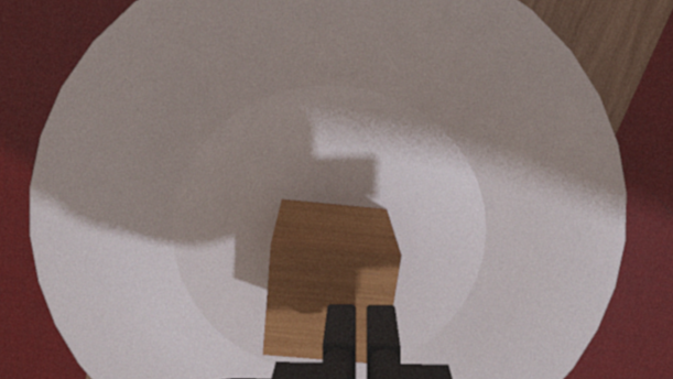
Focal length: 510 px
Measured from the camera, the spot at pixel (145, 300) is 24.3 cm away.
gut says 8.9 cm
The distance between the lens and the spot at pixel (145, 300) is 24.3 cm.
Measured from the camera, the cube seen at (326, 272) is 19.2 cm away.
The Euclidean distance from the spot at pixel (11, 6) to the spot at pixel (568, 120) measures 23.4 cm.
